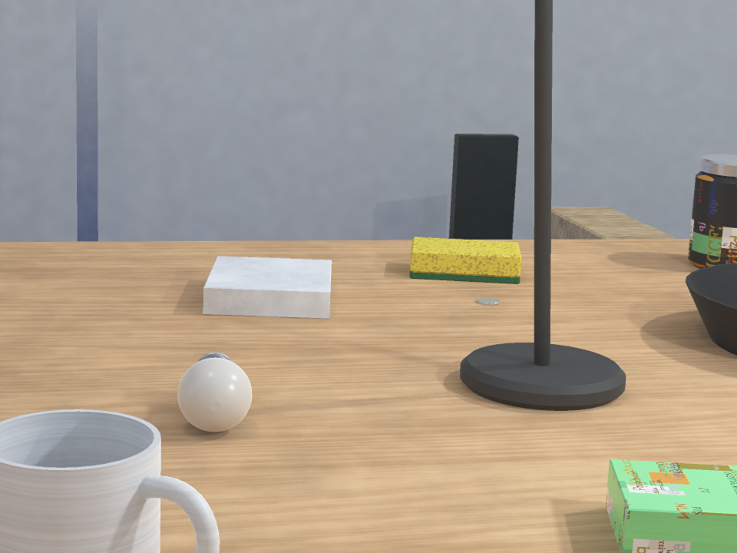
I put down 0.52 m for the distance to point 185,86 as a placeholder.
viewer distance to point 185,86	4.493 m.
